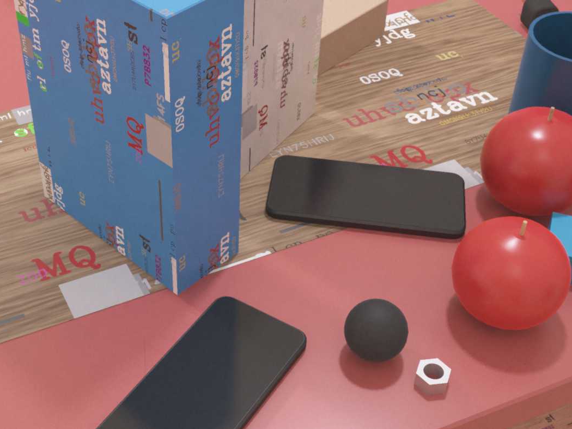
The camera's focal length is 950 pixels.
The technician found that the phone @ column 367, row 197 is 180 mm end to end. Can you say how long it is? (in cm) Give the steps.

True size = 18.0 cm (as stated)
No estimate is needed, so the answer is 18.0 cm.
